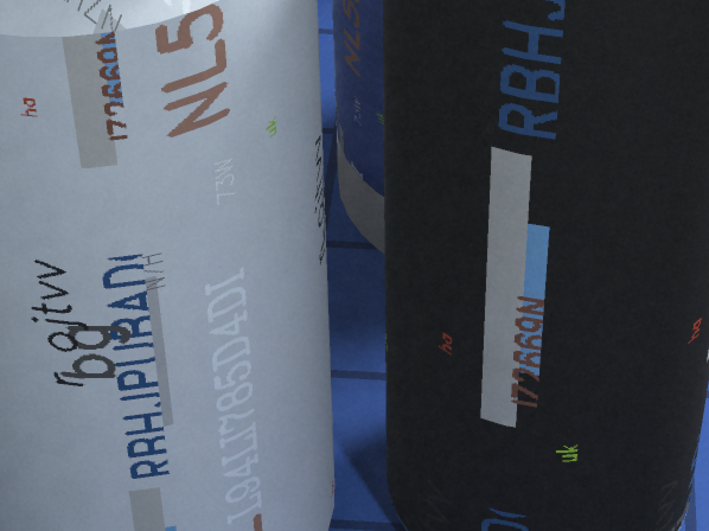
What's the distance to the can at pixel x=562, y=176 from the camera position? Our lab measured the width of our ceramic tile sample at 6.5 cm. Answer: 25.5 cm
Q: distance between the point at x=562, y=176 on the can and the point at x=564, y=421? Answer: 4.8 cm
